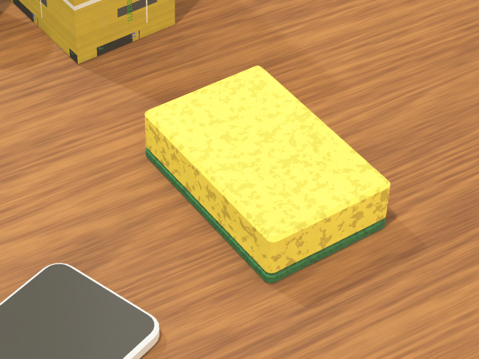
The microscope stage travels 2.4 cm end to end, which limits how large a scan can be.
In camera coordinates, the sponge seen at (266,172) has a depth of 68.5 cm.
